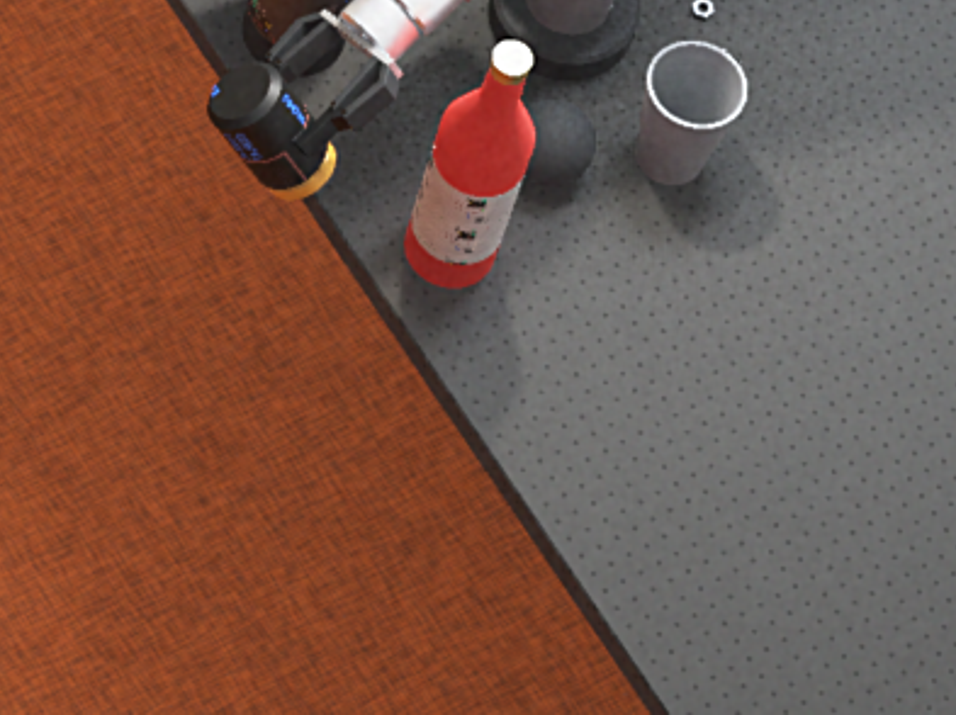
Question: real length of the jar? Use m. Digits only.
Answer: 0.12

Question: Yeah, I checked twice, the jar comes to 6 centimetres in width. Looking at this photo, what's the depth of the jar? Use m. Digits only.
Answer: 3.85

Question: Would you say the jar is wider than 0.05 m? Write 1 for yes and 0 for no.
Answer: 1

